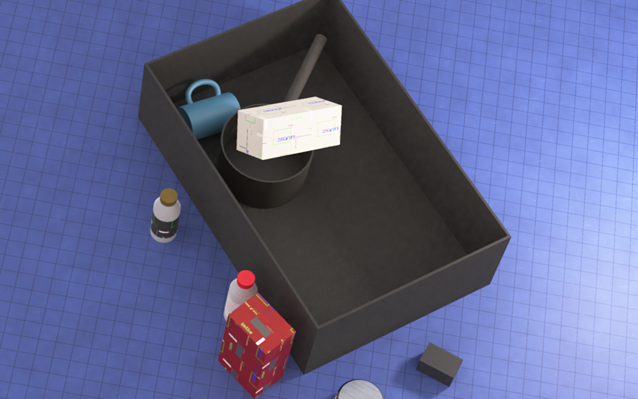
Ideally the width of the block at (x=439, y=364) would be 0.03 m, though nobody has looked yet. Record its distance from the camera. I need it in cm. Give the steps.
Physical size ≈ 6.6 cm
Opposite edges: (422, 355), (456, 373)
Size in pixels = √((456 − 422)² + (373 − 355)²) = 38 px
Focal length ≈ 1920 px
Distance = focal length × physical size / size in pixels = 1920 × 6.6 / 38 = 333.5 cm
